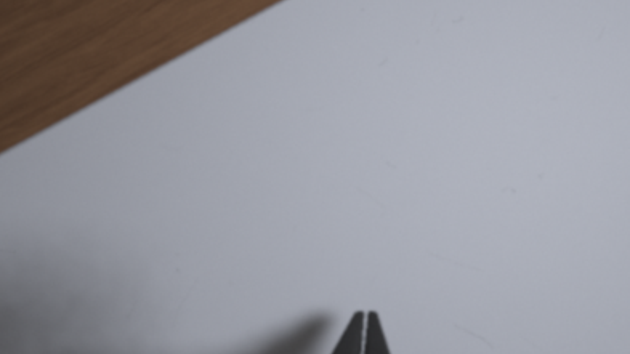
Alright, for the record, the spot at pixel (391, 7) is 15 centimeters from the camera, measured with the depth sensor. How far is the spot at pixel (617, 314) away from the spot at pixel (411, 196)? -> Measured point to point, the spot at pixel (617, 314) and the spot at pixel (411, 196) are 7.6 centimeters apart.
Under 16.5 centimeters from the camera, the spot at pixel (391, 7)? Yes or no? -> Yes.
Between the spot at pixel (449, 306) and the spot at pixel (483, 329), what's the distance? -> In the real scene, the spot at pixel (449, 306) and the spot at pixel (483, 329) are separated by 1.3 centimeters, point to point.
